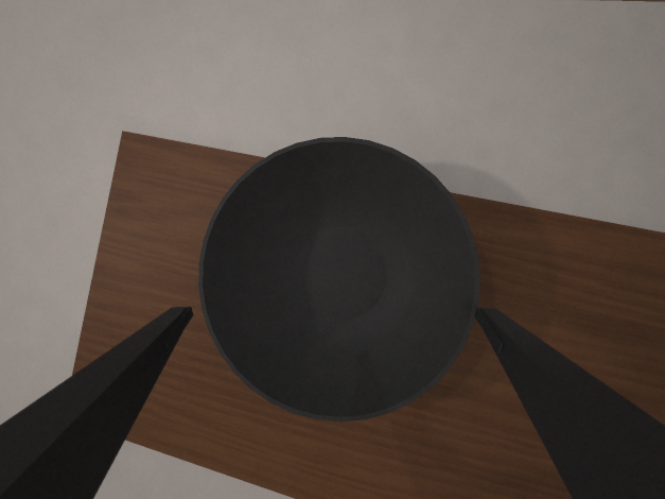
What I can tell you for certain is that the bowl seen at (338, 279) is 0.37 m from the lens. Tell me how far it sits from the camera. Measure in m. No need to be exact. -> According to the information above, 0.37 m.
